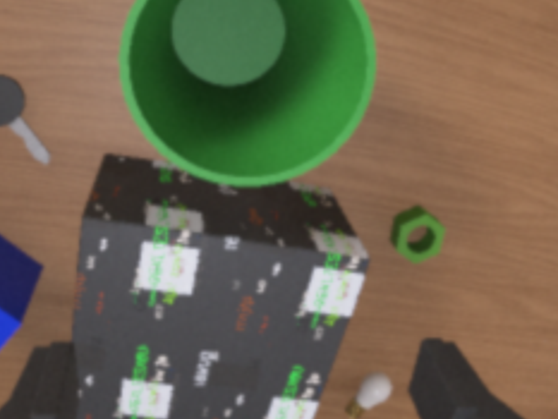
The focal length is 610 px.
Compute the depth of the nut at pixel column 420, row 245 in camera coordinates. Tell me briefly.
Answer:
Roughly 33.5 centimetres.
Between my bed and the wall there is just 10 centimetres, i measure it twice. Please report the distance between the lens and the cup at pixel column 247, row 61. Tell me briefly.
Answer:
Around 28.4 centimetres.
